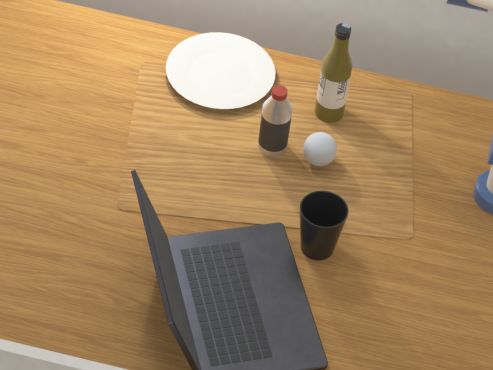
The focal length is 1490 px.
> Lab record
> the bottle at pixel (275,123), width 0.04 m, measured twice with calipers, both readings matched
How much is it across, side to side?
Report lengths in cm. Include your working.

Actual span ≈ 4.0 cm (as stated)
No estimate is needed, so the answer is 4.0 cm.
